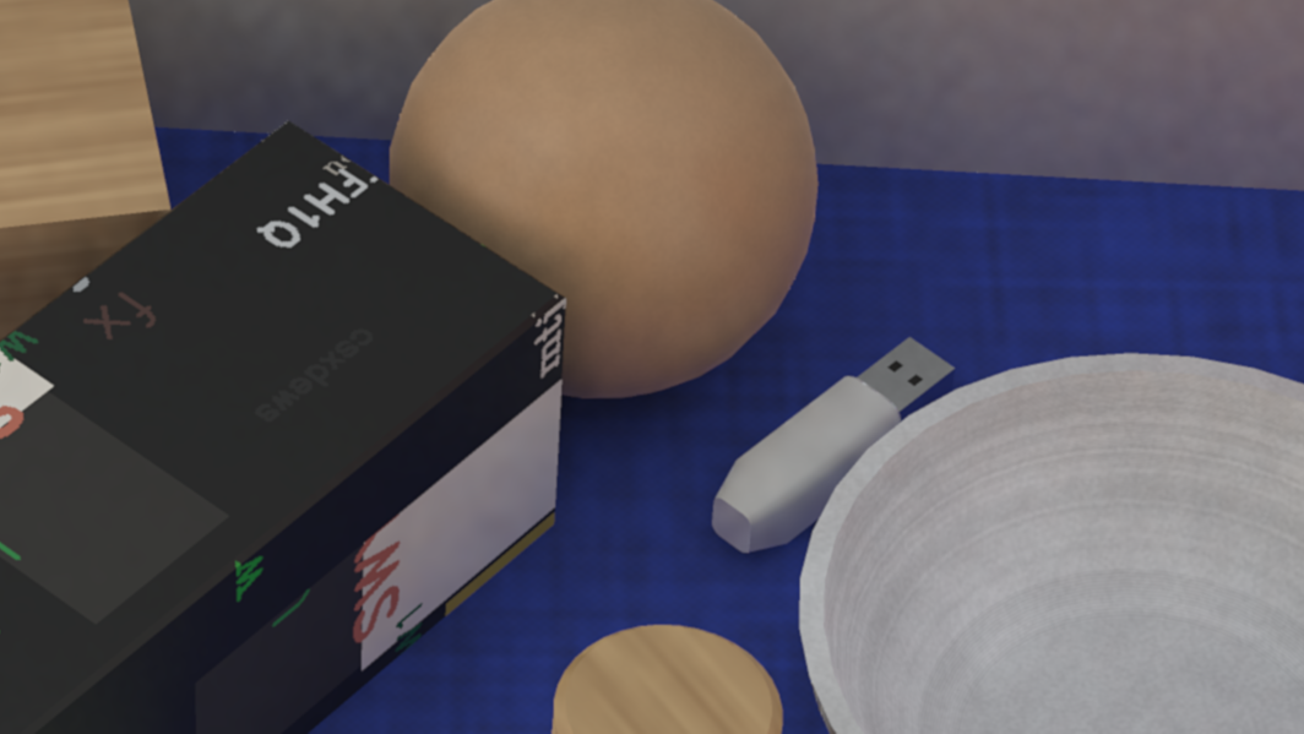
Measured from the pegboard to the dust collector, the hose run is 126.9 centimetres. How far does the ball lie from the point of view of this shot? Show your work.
Real span: about 5.5 cm
Opposite edges: (486, 4), (757, 332)
Apparent span = sqrt((757 - 486)^2 + (332 - 4)^2) = 425 px
Focal length: about 5710 px
Distance from the camera = focal length * real span / apparent span = 5710 * 5.5 / 425 = 73.9 cm
